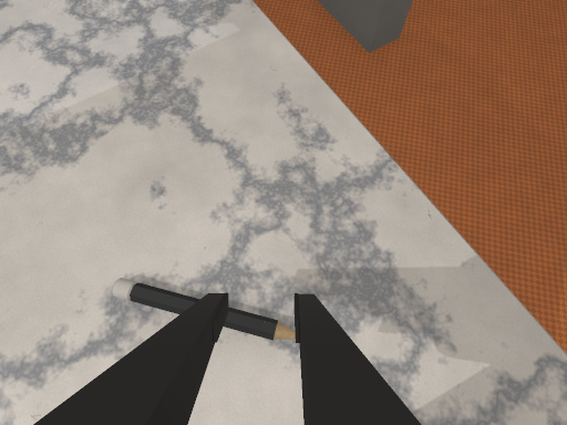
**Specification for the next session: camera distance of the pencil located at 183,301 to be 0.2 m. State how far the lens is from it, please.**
0.17 m.

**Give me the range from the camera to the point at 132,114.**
0.23 m.

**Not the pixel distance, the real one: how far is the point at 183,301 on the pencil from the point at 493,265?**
0.97 m.

